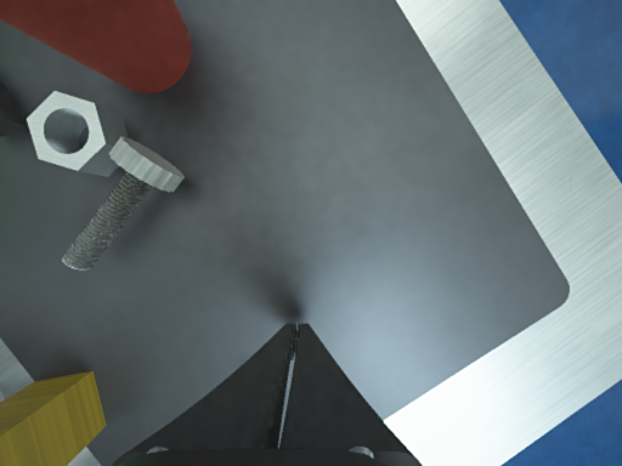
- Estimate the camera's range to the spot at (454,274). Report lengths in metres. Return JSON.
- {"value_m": 0.133}
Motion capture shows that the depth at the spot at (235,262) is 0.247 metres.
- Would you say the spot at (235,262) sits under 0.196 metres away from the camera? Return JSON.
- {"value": false}
